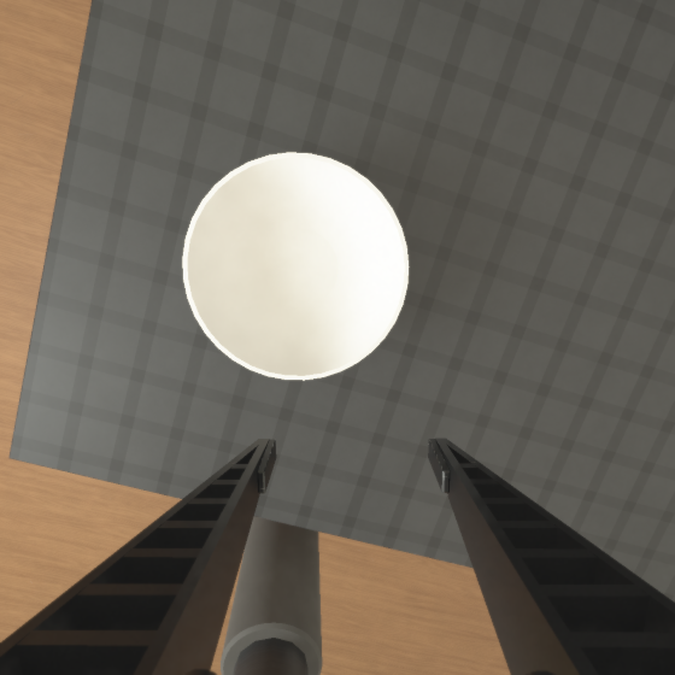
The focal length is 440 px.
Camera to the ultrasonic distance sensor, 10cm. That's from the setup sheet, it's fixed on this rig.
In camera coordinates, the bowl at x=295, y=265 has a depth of 33.2cm.
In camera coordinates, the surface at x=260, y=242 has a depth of 32.6cm.
